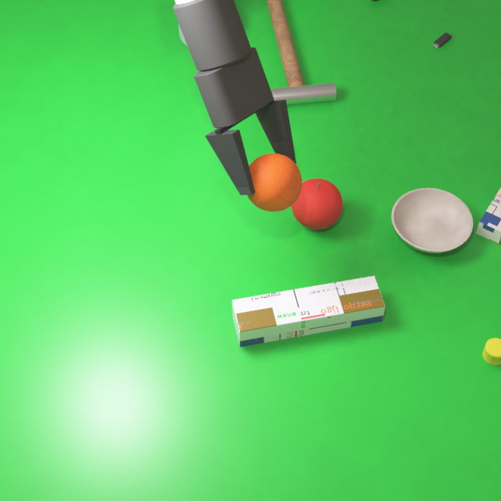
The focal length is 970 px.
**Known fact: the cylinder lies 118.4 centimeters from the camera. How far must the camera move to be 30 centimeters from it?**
88.4 centimeters

